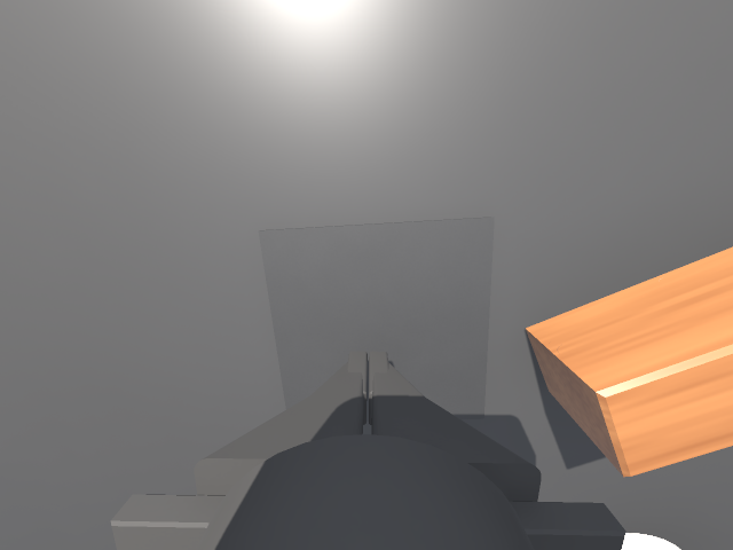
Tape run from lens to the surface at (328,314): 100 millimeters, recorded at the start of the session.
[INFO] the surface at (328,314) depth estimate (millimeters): 100
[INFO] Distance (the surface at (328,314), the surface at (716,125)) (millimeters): 125
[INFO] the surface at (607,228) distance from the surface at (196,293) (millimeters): 134
